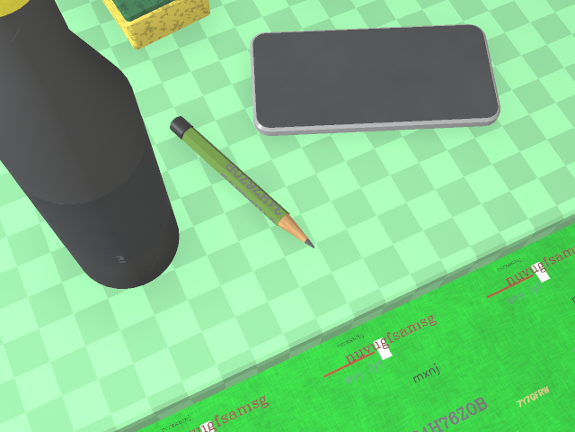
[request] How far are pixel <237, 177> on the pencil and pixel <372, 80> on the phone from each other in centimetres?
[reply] ~10.8 cm
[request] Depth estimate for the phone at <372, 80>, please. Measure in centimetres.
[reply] ~45.1 cm
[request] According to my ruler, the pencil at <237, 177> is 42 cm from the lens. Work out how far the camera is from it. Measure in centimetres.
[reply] 42 cm
